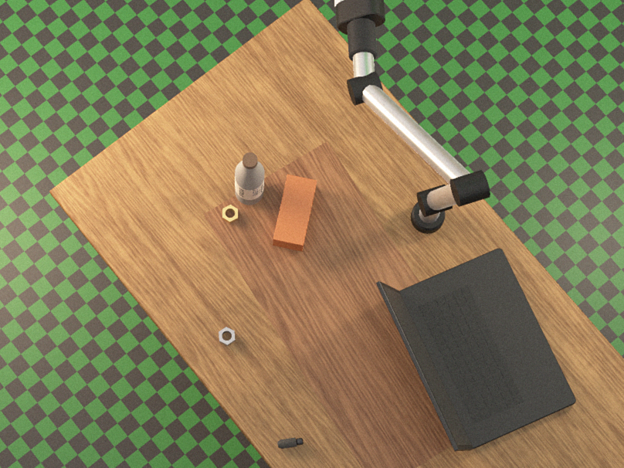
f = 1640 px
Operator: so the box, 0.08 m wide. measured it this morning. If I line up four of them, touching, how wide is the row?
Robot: That would be 0.32 m.
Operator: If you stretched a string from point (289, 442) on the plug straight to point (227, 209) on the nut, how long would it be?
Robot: 0.65 m
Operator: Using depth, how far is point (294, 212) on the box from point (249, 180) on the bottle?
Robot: It comes to 0.19 m.
